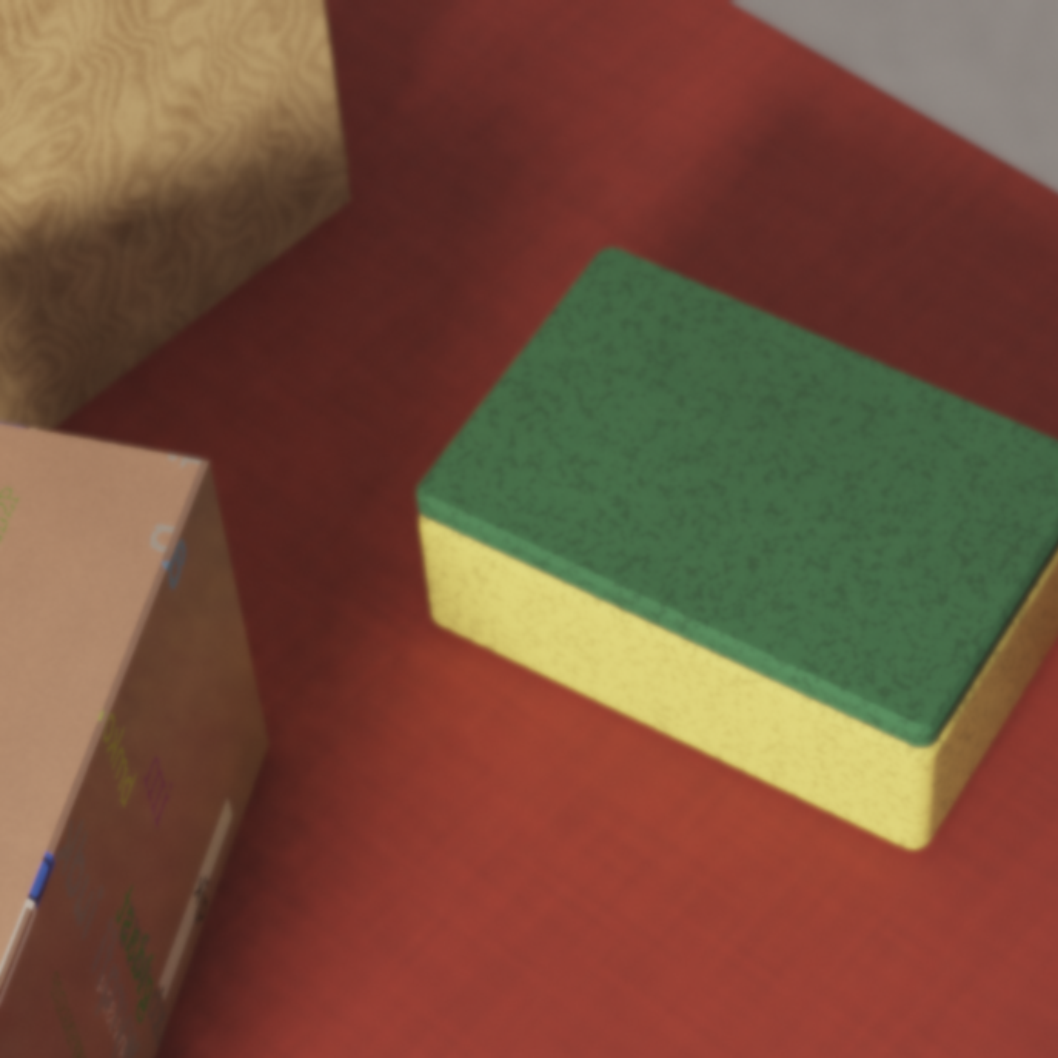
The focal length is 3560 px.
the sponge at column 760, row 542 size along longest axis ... 9.3 cm.
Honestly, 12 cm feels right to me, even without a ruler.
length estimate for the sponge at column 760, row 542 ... 9.3 cm.
